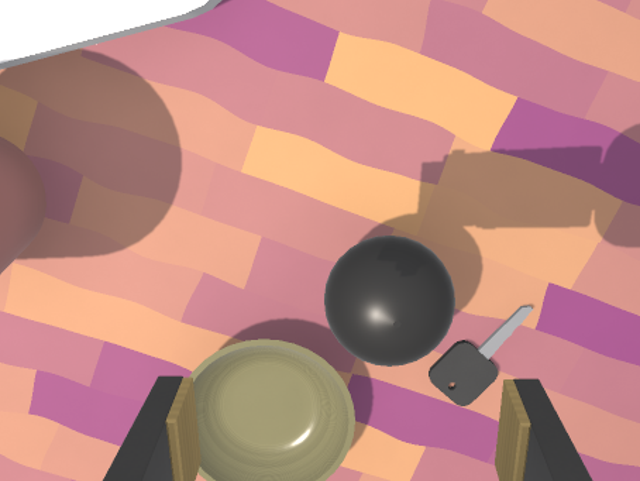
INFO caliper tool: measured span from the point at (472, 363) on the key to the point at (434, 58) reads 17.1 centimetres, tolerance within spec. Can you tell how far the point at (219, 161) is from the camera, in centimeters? 35.8
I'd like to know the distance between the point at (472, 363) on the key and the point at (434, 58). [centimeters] 17.1
